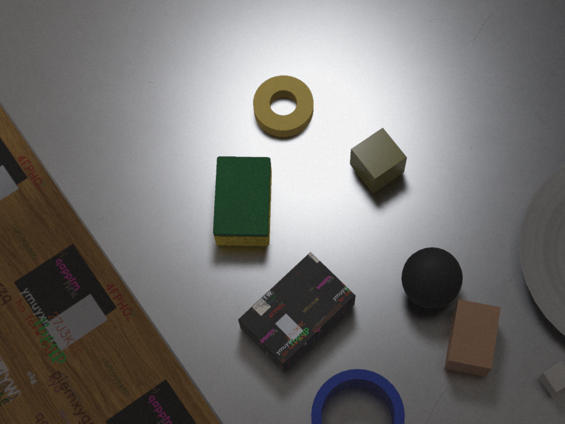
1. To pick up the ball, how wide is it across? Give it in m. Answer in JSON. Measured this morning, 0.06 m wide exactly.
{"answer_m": 0.06}
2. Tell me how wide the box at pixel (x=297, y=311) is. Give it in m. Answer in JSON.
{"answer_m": 0.069}
